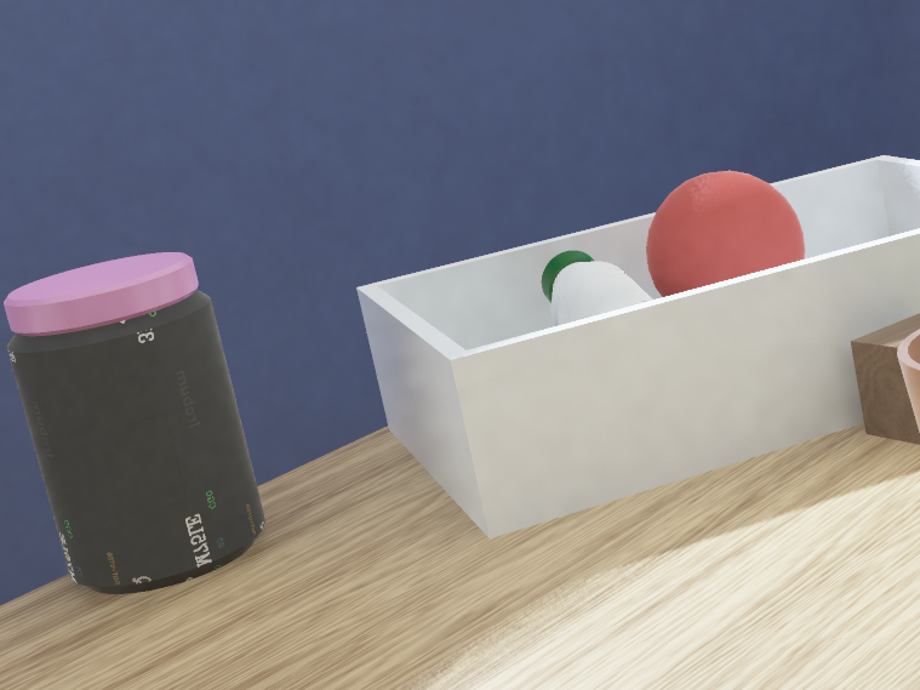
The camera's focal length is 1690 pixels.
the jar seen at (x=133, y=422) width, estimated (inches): 3.1
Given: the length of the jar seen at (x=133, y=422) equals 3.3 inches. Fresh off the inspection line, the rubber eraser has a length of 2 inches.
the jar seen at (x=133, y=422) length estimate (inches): 3.3
